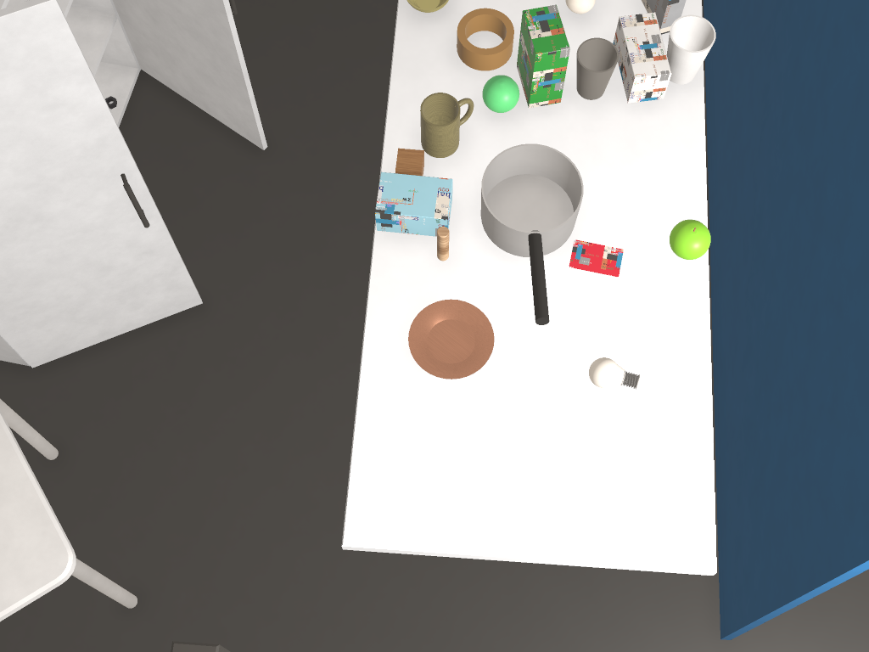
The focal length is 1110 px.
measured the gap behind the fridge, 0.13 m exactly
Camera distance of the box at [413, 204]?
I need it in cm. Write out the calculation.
True size ≈ 12.4 cm
Endpoints: (377, 200), (450, 208)
Size in the image = √((450 - 377)² + (208 - 200)²) = 73 px
Distance = focal length × true size / size in the image = 1110 × 12.4 / 73 = 188.5 cm
